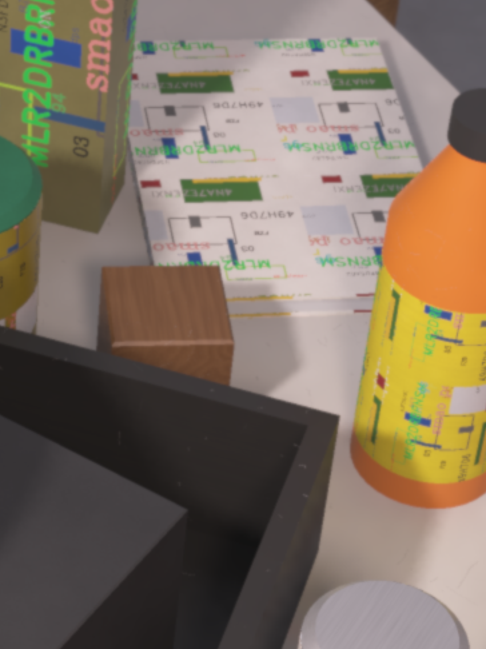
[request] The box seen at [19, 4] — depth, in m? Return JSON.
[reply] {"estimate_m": 1}
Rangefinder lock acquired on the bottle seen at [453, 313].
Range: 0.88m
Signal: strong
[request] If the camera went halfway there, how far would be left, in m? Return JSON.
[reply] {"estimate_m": 0.44}
